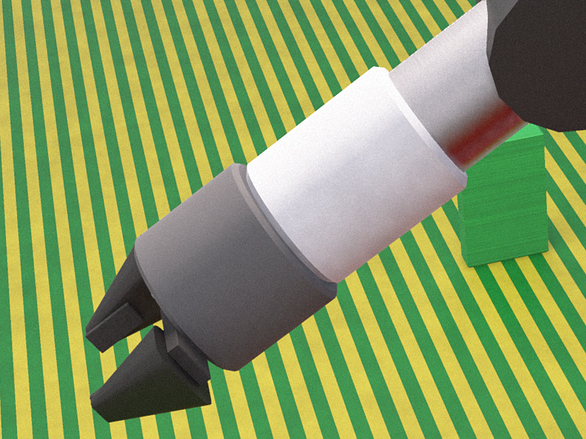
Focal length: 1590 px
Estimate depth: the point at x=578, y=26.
0.606 m.
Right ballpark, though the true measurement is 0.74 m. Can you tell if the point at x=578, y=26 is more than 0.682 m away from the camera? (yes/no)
Yes.
